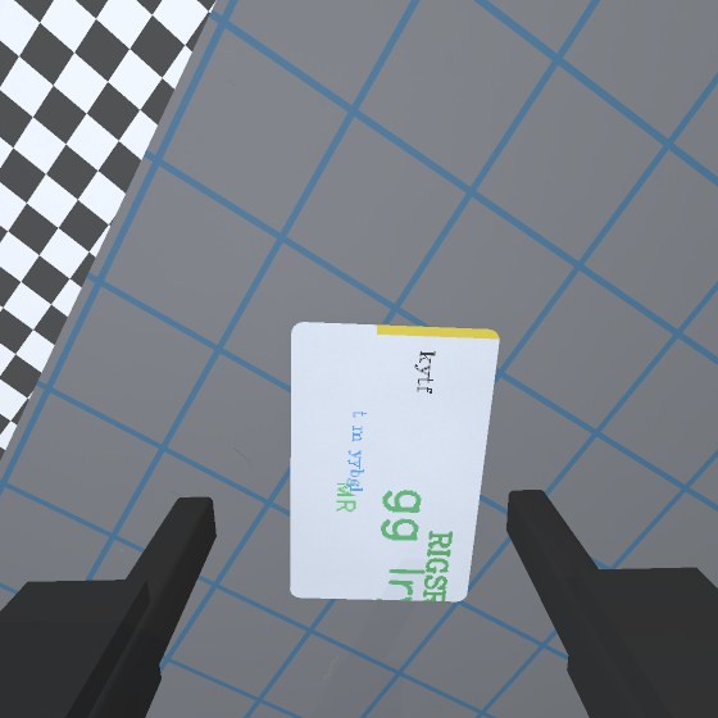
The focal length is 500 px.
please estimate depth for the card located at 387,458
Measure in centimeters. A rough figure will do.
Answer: ~14 centimetres
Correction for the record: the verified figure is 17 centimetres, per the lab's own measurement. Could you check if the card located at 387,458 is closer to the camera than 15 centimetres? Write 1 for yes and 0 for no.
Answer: 0
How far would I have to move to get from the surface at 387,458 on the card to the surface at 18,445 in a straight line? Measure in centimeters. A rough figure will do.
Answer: ~12 centimetres
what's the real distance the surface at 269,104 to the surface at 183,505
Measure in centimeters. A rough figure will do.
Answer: ~11 centimetres
